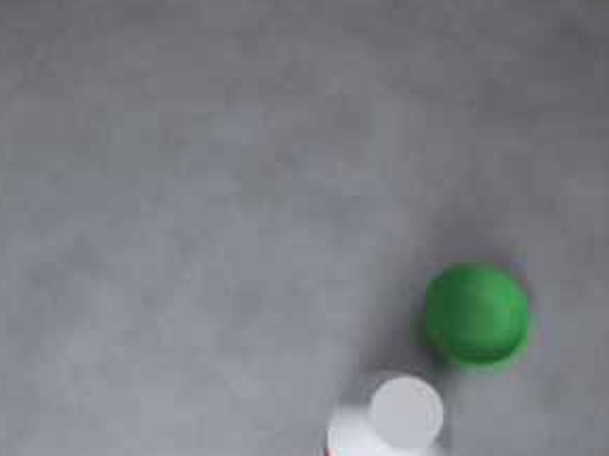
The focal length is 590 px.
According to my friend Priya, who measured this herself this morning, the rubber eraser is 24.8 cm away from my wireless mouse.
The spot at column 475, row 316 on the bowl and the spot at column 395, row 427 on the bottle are 19.5 cm apart.
